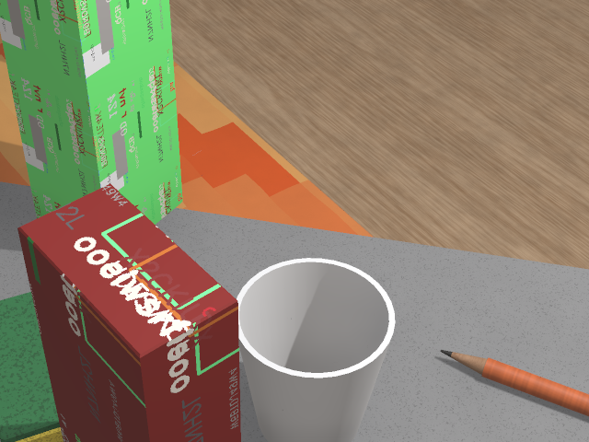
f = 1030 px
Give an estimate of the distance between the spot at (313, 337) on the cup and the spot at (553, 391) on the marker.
Around 136 mm
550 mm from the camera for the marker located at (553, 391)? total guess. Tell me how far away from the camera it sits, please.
Around 572 mm
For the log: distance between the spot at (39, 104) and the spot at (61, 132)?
Around 20 mm
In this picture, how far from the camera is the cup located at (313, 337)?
Around 569 mm
